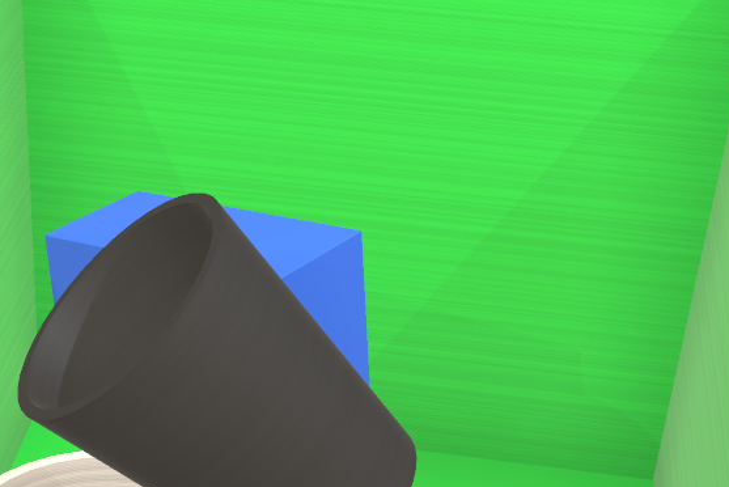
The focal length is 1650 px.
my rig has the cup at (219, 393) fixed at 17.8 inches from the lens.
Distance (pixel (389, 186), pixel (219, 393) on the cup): 11.7 inches.
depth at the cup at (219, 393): 17.8 inches.
